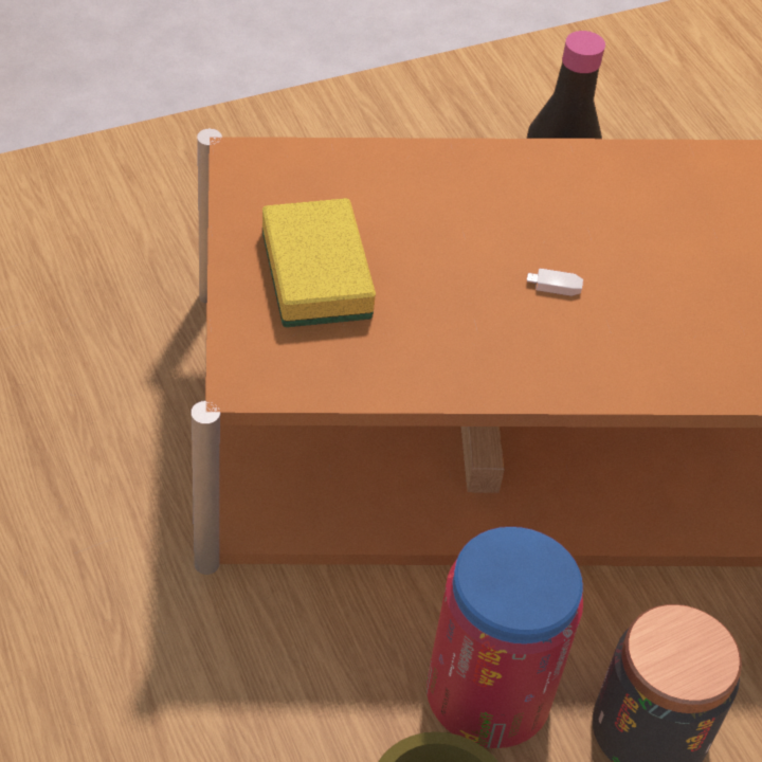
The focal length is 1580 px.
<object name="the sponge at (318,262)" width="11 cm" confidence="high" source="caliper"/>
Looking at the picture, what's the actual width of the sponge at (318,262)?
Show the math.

Physical size ≈ 11.0 cm (given)
So the width is 11.0 cm.
